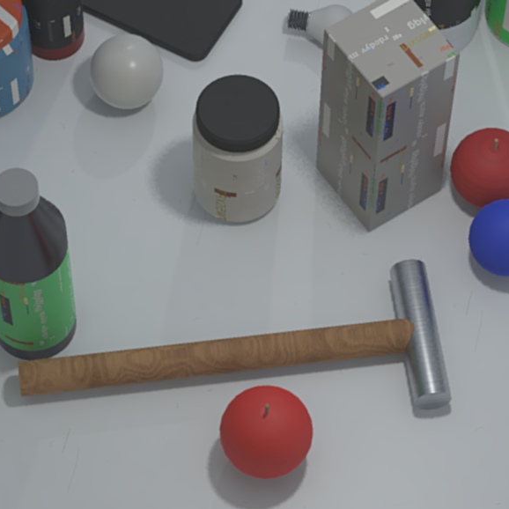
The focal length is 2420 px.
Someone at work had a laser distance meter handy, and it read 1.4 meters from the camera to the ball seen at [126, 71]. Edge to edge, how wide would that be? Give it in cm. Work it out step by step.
Distance: about 140.0 cm (as stated)
Edge pixels: (90, 71), (163, 71)
Size in the image = 163 - 90 = 73 px
True size = distance * size in the image / focal length = 140.0 * 73 / 2420 = 4.2 cm
